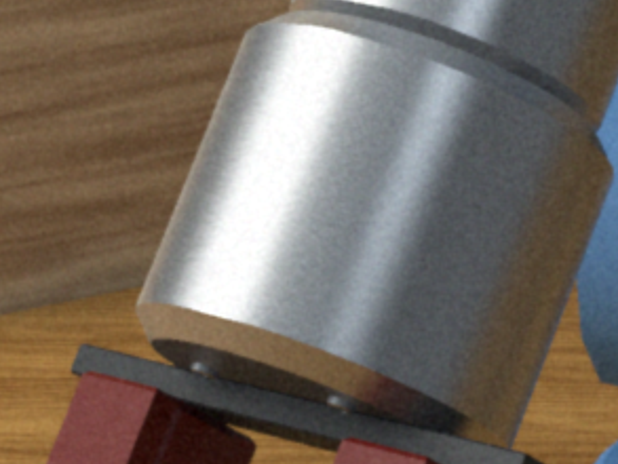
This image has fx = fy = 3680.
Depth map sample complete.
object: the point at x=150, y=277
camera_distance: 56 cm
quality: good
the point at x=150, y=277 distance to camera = 56 cm
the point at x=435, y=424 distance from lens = 54.4 cm
